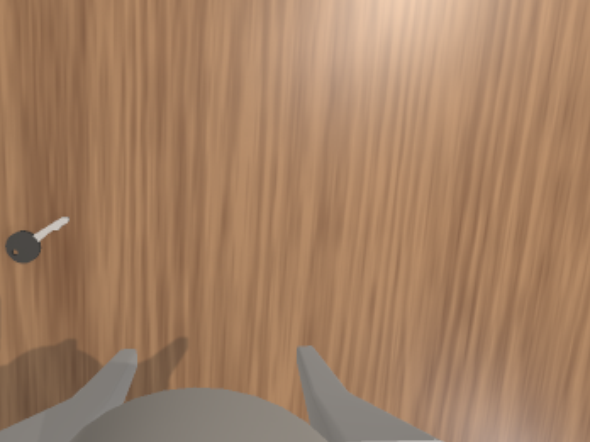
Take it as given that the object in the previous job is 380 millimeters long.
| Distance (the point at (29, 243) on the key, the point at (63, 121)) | 83 millimeters |
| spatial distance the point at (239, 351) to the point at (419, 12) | 254 millimeters |
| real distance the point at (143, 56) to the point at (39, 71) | 65 millimeters |
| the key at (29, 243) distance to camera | 279 millimeters |
